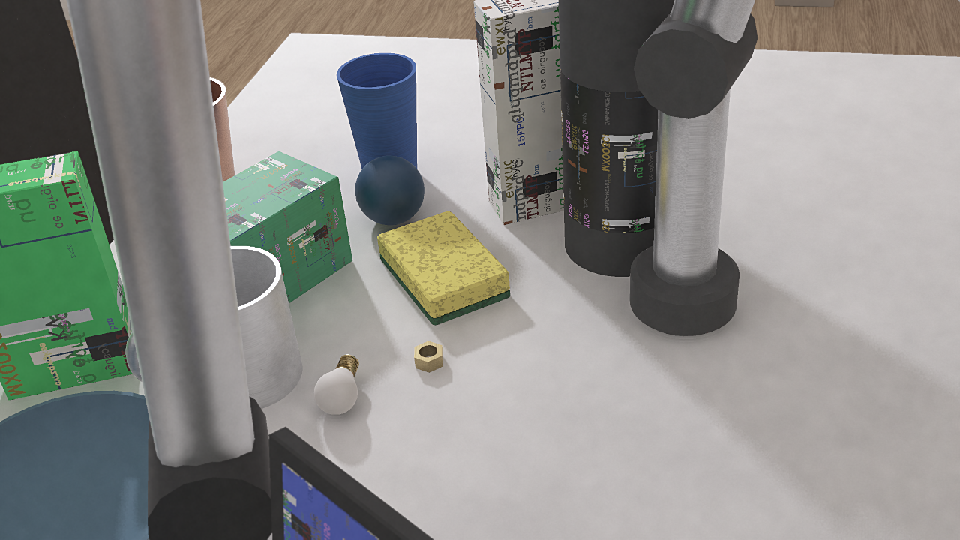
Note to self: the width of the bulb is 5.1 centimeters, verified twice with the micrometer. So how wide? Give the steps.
Real size = 5.1 cm, as given
No estimate is needed, so the answer is 5.1 cm.
